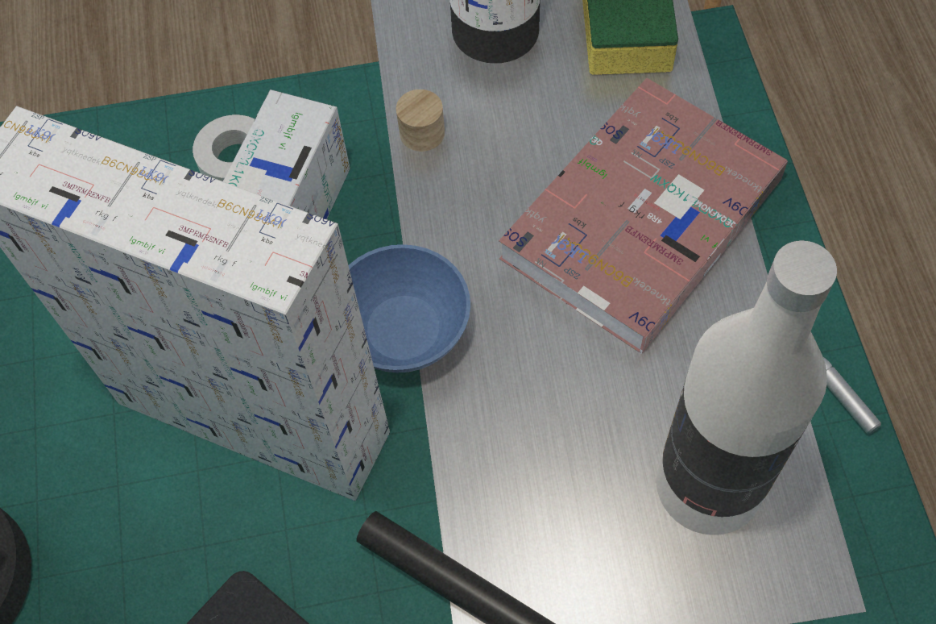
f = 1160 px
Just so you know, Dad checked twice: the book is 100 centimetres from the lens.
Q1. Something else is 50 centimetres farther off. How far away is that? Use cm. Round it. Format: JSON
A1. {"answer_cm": 150}

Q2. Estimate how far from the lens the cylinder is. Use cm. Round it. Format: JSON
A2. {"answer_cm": 104}

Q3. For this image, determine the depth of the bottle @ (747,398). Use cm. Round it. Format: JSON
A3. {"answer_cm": 70}

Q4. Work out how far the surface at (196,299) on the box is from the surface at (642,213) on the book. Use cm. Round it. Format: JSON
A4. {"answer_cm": 45}

